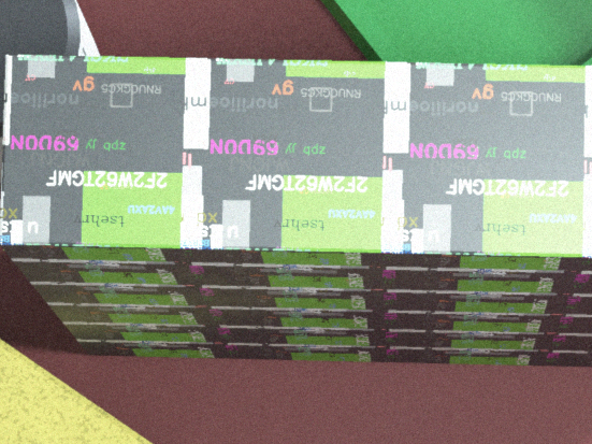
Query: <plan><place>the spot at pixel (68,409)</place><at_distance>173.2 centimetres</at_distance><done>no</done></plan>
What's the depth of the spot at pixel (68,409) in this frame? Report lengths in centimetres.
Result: Approx. 138.1 cm.
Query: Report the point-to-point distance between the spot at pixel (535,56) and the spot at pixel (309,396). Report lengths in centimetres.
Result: Approx. 15 cm.
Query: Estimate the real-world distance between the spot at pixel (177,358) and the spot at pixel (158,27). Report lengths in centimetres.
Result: Approx. 12.3 cm.
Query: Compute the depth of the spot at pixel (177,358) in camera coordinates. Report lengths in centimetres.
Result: Approx. 142.2 cm.
